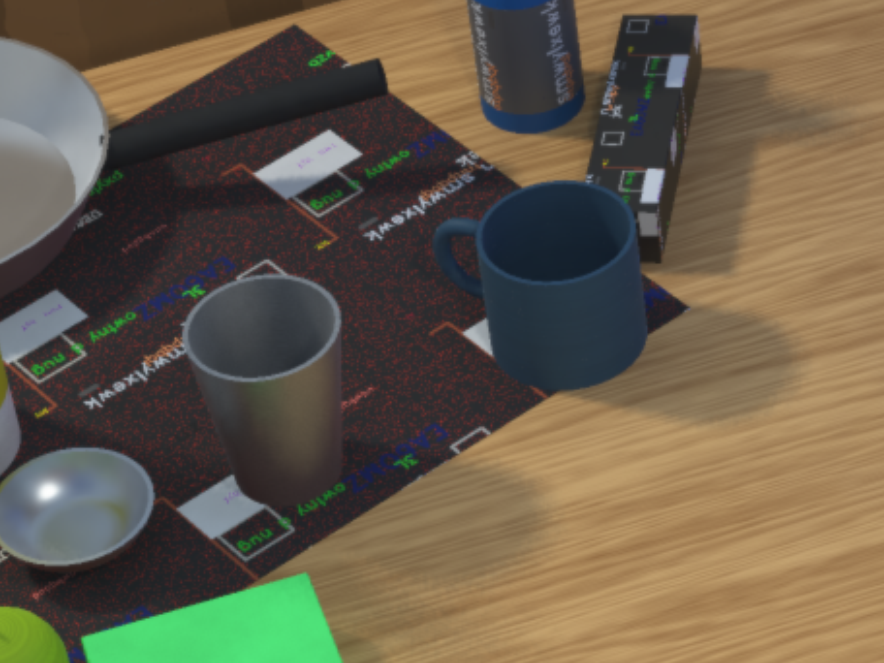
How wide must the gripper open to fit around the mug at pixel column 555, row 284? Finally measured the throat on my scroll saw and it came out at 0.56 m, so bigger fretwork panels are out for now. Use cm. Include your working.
Depth ≈ 238.5 cm
Edge pixels: (487, 318), (638, 252)
Size in pixels = sqrt((638 - 487)^2 + (318 - 252)^2) = 165 px
Focal length ≈ 4340 px
Real size = depth * size in pixels / focal length = 238.5 * 165 / 4340 = 9.1 cm
